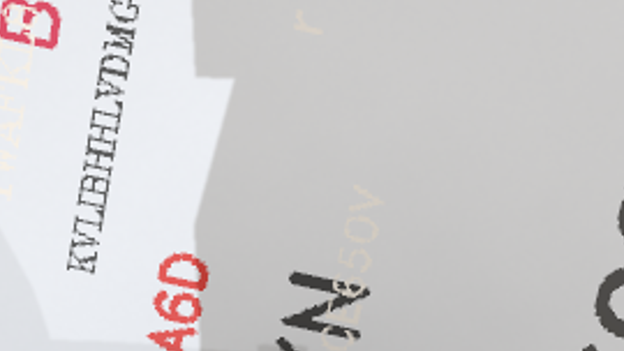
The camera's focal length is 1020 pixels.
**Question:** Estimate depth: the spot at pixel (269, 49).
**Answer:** around 11.3 cm

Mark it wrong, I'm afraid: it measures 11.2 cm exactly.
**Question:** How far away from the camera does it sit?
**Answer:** 11.2 cm

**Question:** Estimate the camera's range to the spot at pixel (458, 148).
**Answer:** around 11.1 cm

